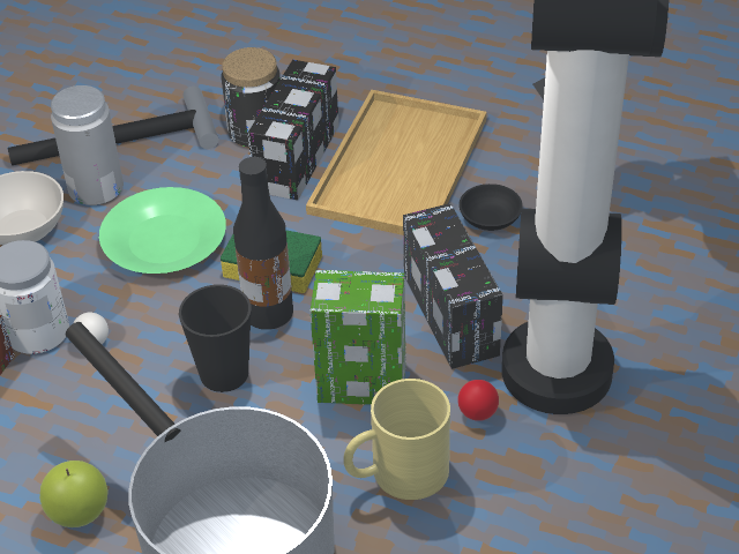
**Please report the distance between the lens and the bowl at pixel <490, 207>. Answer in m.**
1.86 m

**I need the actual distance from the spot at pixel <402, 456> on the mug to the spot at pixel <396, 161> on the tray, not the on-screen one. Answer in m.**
0.56 m

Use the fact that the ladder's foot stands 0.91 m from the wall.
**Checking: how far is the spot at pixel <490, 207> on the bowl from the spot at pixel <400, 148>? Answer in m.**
0.17 m

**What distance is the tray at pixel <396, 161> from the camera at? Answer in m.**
1.93 m

